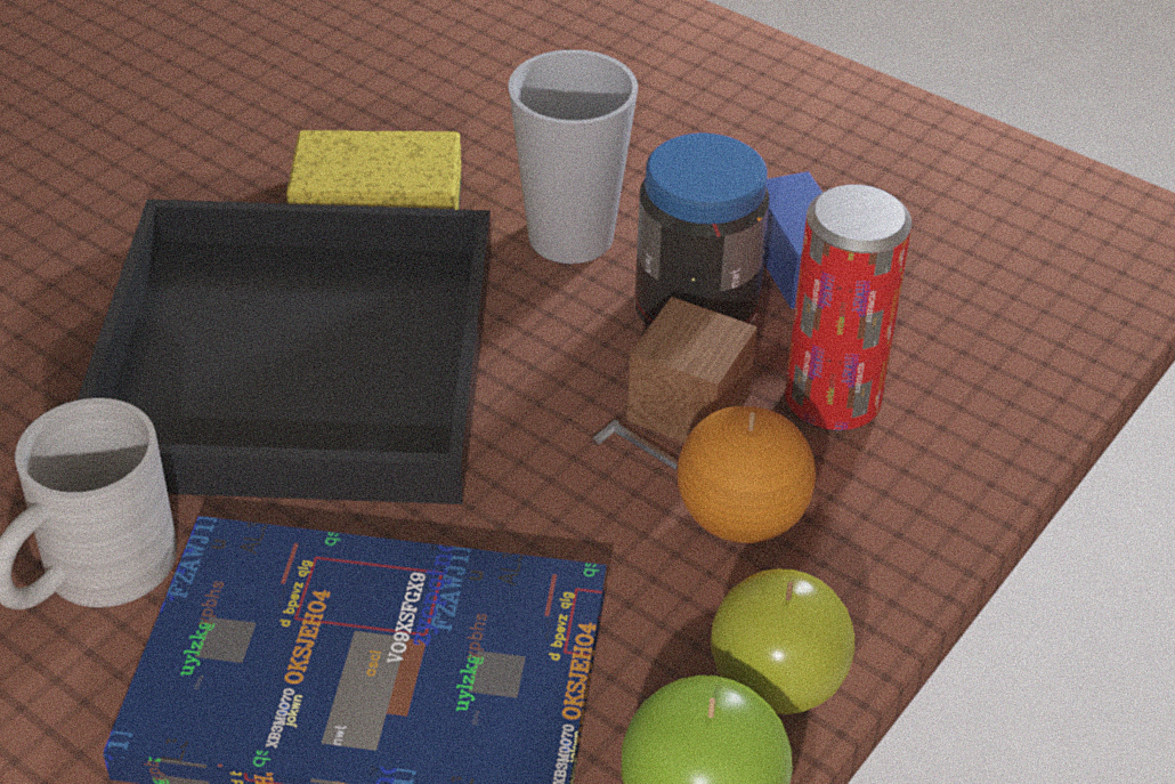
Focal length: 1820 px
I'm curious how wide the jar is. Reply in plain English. Width-wise, the jar comes in at 2.8 inches.
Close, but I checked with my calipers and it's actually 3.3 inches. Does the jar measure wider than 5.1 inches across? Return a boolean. False
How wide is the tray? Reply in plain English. The width across the tray works out to 9.7 inches.
